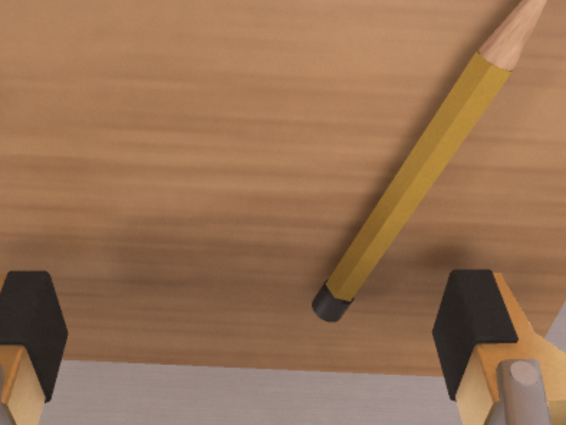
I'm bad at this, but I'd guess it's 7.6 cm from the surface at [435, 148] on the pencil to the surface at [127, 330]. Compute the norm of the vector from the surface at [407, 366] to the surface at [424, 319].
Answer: 1.9 cm.
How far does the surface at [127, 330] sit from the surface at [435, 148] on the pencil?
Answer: 8.8 cm.
